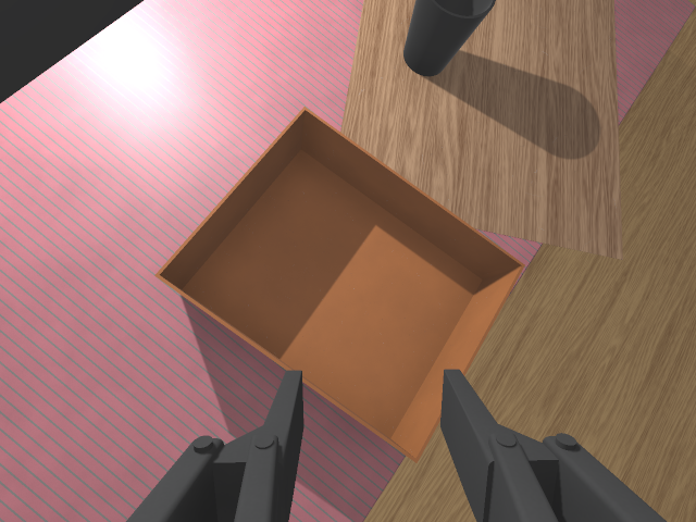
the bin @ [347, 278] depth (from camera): 41.2 cm
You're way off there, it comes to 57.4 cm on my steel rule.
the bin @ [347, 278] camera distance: 57.4 cm
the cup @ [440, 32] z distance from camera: 58 cm
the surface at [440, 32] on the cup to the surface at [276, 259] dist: 42.1 cm
